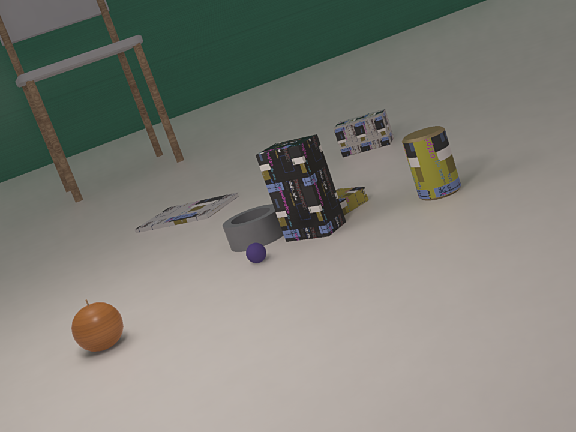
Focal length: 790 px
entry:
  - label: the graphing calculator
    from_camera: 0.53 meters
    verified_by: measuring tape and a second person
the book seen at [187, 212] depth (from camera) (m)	1.865
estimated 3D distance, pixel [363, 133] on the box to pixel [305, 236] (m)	0.602
